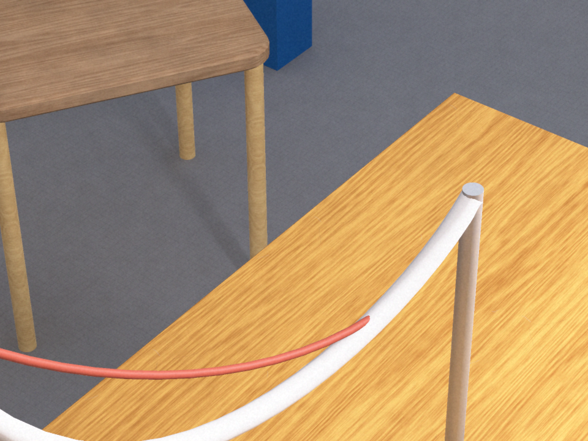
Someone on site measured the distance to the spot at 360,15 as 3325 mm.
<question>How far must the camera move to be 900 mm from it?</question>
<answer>That would be 2425 mm.</answer>
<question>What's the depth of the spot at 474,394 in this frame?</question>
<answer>1268 mm from the camera.</answer>
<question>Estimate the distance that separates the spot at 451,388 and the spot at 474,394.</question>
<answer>Straight line: 199 mm.</answer>
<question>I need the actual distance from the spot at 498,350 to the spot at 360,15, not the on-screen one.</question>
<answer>It comes to 2083 mm.</answer>
